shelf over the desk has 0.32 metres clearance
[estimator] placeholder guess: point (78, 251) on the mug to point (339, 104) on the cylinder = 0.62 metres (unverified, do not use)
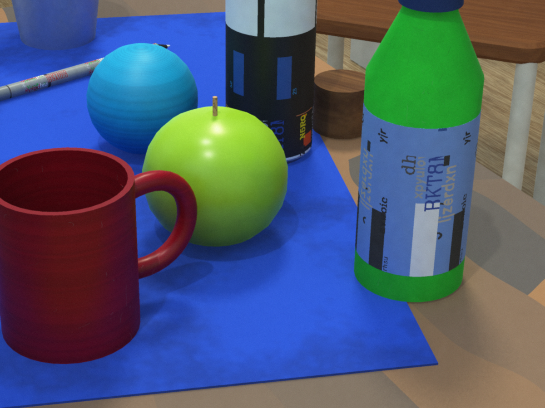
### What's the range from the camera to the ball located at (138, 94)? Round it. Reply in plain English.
It's 0.71 metres away.

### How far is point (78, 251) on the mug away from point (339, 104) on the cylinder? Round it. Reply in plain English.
Just about 0.27 metres.

